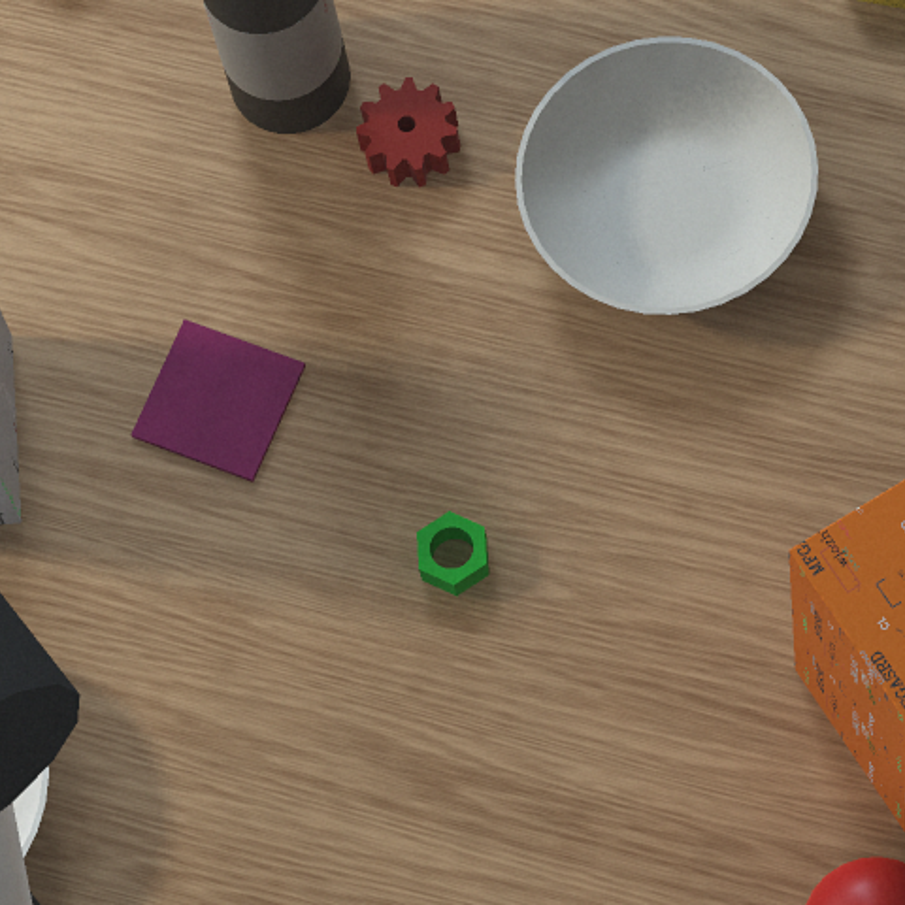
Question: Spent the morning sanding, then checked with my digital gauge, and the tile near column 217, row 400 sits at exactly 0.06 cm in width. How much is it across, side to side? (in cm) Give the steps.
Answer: 0.06 cm can't be right, so I'll go by the picture.
Distance: about 230.1 cm
Edges: (159, 374), (278, 426)
Size in pixels = sqrt((278 - 159)^2 + (426 - 374)^2) = 130 px
Focal length: about 4780 px
True size = distance * size in pixels / focal length = 230.1 * 130 / 4780 = 6.3 cm
